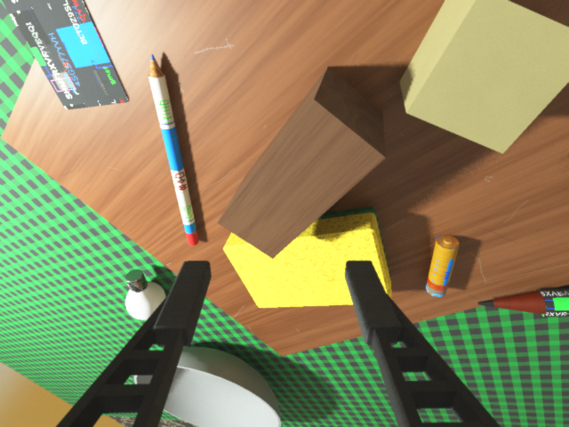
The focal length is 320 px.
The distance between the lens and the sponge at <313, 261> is 22.4 cm.
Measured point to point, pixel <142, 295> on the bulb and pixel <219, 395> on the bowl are 24.4 cm apart.
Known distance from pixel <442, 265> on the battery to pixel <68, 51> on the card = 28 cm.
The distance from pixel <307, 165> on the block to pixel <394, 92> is 6.8 cm.
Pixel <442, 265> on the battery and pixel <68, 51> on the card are 28 cm apart.
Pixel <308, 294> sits 25 cm from the camera.
